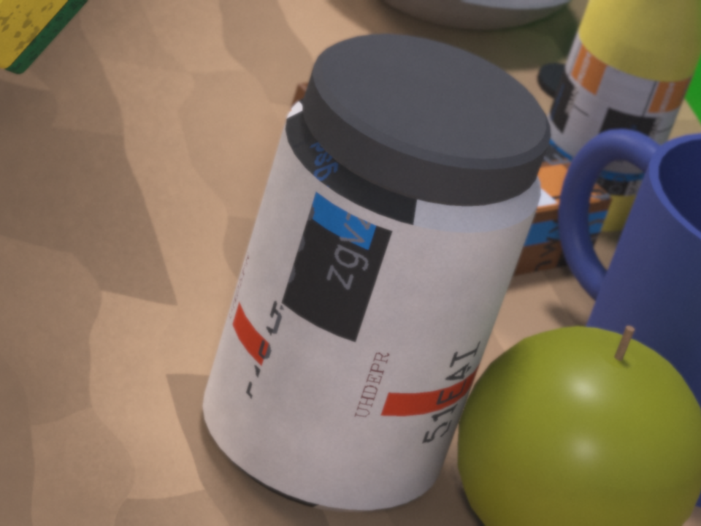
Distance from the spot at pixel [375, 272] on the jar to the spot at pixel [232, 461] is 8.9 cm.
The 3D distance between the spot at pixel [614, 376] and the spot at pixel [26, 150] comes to 23.9 cm.
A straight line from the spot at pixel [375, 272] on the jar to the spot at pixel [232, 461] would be 8.9 cm long.
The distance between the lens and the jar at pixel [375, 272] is 67.7 cm.
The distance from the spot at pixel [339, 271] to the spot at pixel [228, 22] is 29.8 cm.
